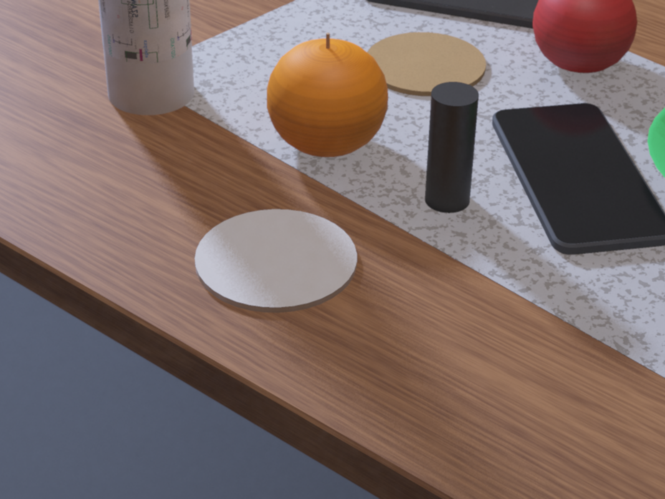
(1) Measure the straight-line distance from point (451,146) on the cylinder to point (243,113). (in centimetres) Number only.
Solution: 18.2
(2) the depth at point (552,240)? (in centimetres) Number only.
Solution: 83.4
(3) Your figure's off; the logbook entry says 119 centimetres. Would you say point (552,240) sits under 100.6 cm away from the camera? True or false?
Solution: false
